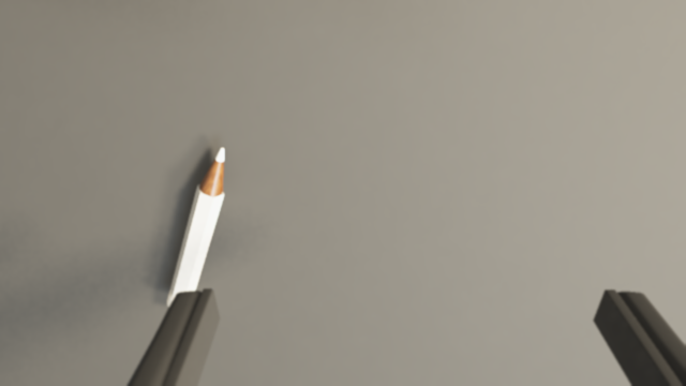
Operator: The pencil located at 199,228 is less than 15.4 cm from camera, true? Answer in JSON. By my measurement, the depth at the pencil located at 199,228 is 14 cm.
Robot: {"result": true}
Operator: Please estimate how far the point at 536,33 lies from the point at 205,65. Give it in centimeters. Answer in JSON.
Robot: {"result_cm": 8.6}
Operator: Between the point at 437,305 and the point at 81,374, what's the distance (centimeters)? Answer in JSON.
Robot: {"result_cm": 15.7}
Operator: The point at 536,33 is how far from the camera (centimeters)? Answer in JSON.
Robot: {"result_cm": 11.1}
